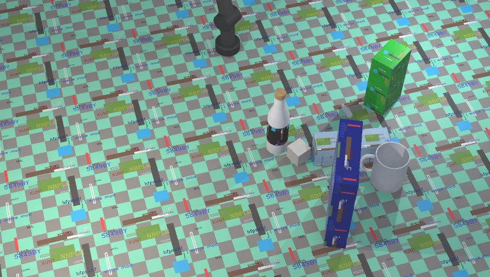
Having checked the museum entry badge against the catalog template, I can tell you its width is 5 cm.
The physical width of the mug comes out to 13 cm.
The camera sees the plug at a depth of 246 cm.
